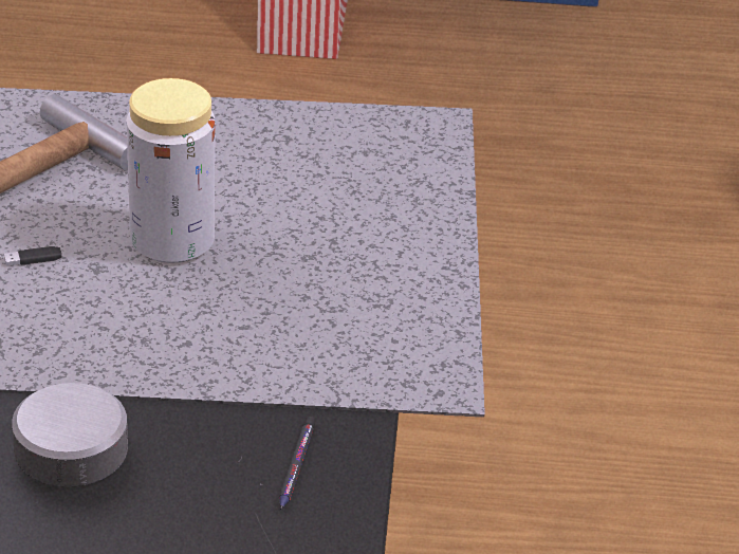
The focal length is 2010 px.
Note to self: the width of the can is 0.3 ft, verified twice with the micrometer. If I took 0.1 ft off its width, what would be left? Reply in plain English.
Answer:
That would be 0.2 ft.
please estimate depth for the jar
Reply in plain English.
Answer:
Depth: 5.8 ft.
